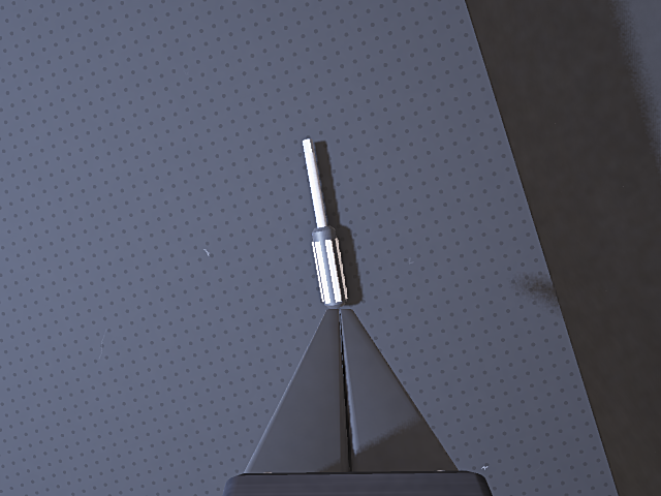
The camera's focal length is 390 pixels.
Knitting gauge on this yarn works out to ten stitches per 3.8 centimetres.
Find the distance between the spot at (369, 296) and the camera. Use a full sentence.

The z-distance from the camera to the spot at (369, 296) is 30.2 centimetres.

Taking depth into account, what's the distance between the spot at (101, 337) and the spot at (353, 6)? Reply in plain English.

Straight-line distance, the spot at (101, 337) to the spot at (353, 6): 32.3 centimetres.

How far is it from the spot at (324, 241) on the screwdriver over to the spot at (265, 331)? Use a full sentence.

Taking depth into account, the spot at (324, 241) on the screwdriver and the spot at (265, 331) are 8.9 centimetres apart.

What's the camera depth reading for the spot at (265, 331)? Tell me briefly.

The depth at the spot at (265, 331) is 30.9 centimetres.

